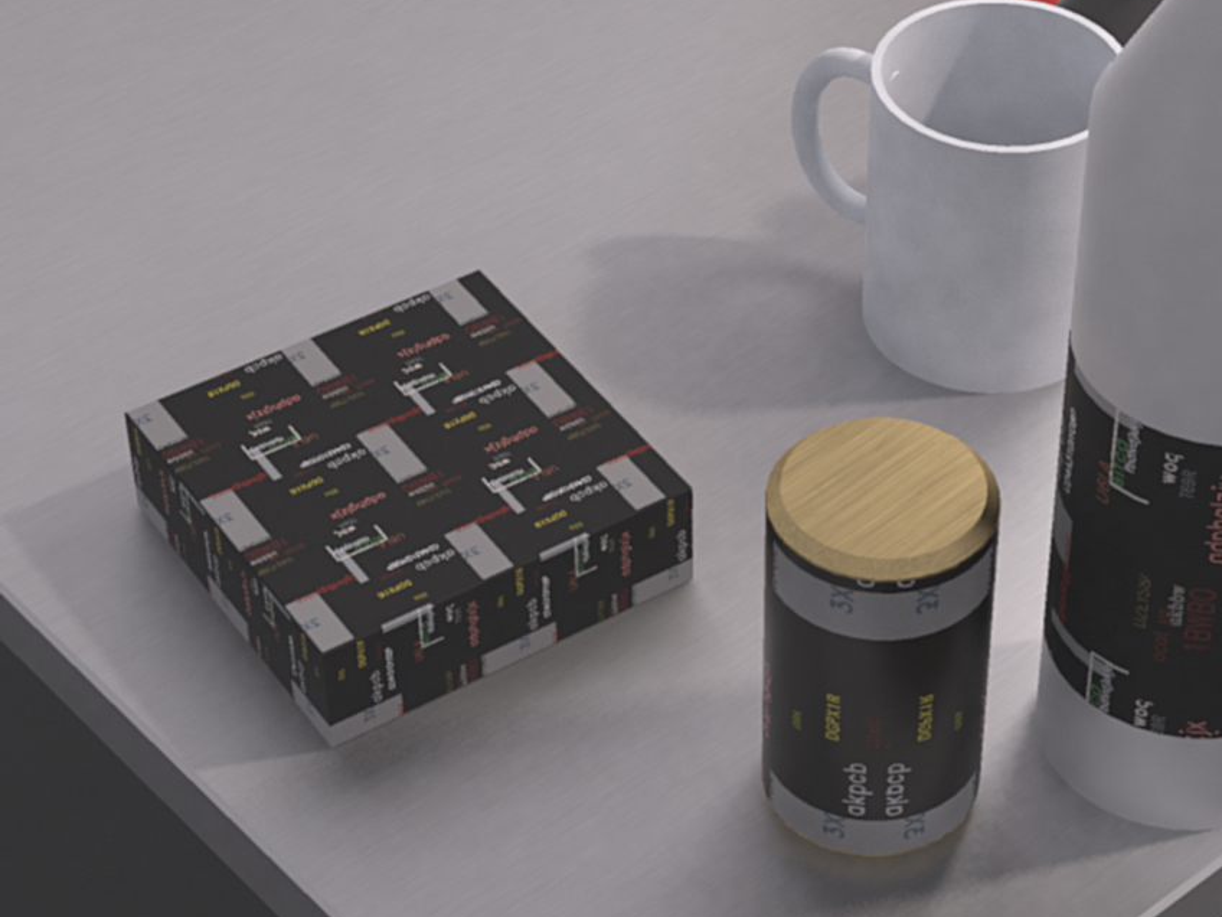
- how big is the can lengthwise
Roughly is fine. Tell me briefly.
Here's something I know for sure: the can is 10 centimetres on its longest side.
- 10 centimetres, as you mentioned.
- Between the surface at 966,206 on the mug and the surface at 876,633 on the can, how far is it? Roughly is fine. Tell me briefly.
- 16 centimetres
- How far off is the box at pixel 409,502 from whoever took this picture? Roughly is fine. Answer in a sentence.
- The depth is 79 centimetres.
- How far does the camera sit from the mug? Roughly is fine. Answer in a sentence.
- The depth is 84 centimetres.
